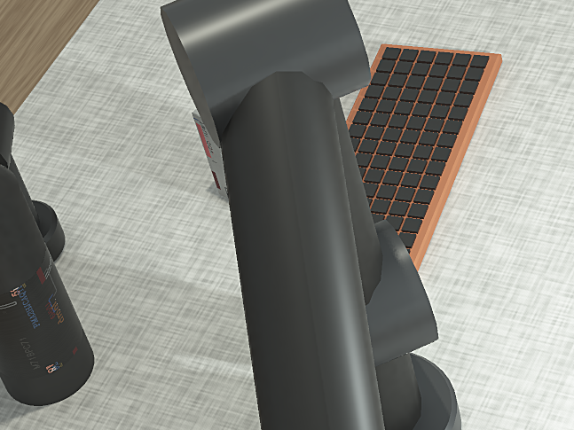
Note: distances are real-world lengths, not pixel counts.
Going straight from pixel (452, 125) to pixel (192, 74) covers 0.61 m.
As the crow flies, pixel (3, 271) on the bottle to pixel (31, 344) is 0.1 m.
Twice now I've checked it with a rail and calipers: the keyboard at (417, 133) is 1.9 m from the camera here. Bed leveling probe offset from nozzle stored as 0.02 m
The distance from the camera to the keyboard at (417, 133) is 1.9 m.
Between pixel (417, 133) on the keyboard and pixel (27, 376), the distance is 0.44 m.
